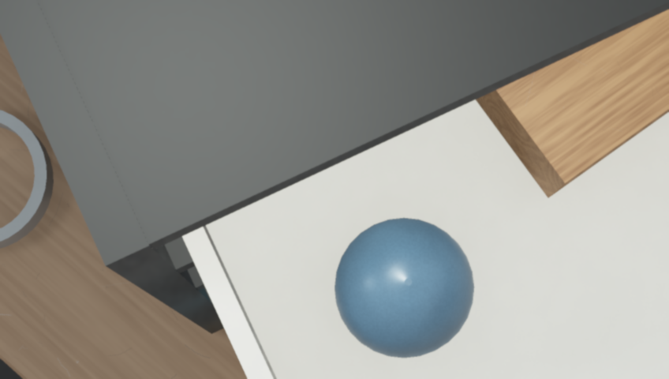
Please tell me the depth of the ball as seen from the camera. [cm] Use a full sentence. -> The scene depth at the ball is 50.4 cm.
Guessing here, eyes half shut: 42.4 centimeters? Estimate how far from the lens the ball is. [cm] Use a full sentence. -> The ball is at a depth of 50.4 cm.
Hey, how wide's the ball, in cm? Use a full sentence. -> Width-wise, the ball comes in at 5.1 cm.
